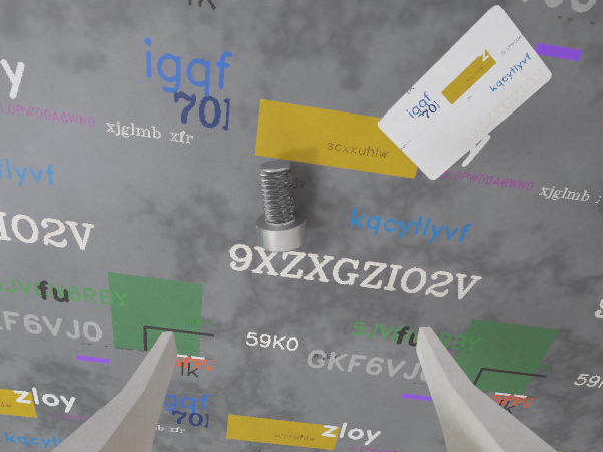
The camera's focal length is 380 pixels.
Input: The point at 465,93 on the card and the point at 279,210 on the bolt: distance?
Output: Between the point at 465,93 on the card and the point at 279,210 on the bolt, the distance is 12.7 cm.
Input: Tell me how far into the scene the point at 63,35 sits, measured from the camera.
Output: The distance between the lens and the point at 63,35 is 20.8 cm.
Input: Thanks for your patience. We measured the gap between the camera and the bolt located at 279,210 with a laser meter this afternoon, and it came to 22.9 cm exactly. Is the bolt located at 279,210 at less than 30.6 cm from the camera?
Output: yes
